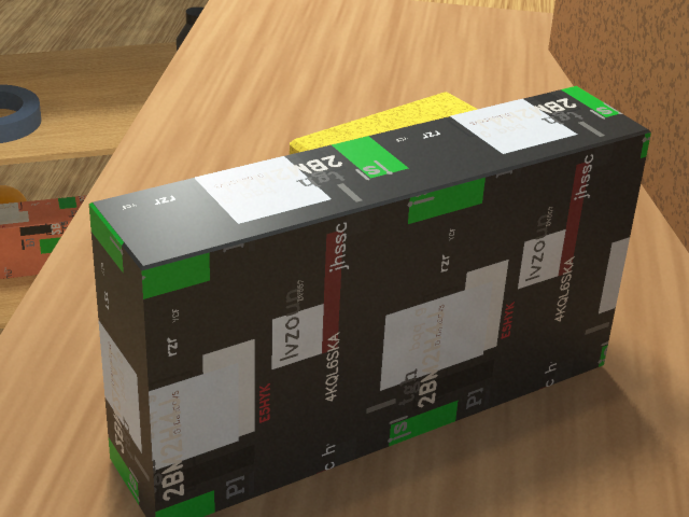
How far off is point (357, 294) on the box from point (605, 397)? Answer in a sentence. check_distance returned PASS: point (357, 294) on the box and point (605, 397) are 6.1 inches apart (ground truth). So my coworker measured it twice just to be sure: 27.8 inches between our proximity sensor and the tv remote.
It comes to 6.1 inches.

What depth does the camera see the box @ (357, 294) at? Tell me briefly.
Depth: 18.3 inches.

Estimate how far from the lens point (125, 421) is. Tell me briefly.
18.6 inches.

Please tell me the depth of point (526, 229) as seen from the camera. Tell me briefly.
19.6 inches.

